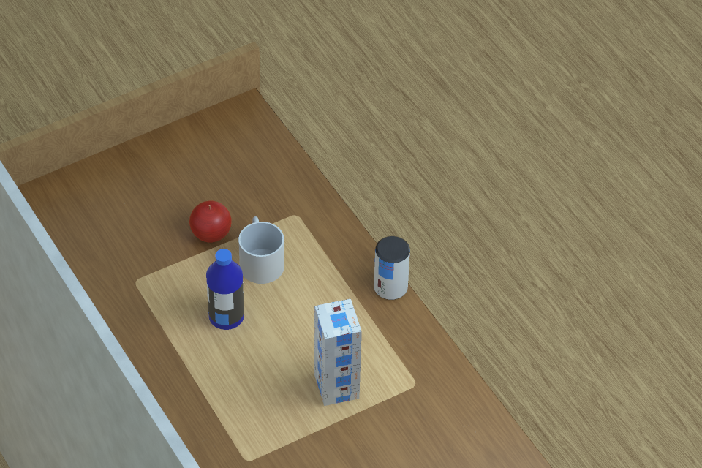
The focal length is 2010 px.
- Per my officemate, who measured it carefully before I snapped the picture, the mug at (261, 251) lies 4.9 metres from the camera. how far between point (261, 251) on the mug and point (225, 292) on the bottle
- Approximately 0.28 metres
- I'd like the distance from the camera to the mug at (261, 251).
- 4.9 metres
